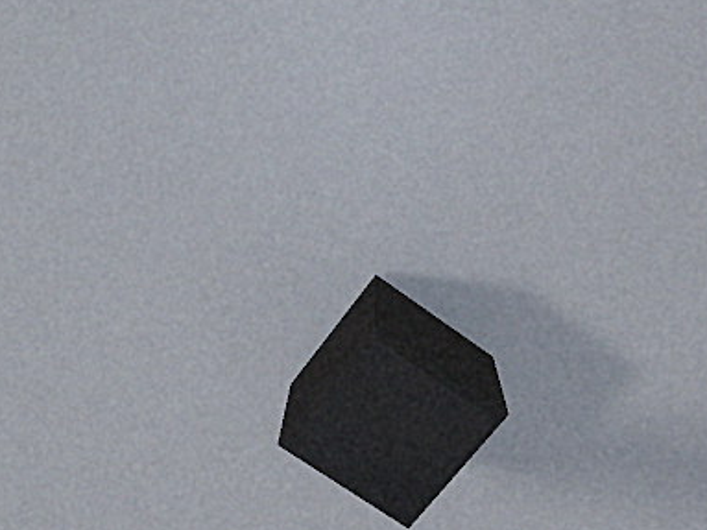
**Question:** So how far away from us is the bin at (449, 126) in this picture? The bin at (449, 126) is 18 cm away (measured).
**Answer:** 18 cm

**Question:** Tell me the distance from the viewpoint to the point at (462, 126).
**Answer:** Roughly 18 cm

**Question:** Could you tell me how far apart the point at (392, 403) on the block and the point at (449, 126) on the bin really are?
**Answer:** Roughly 5.3 cm

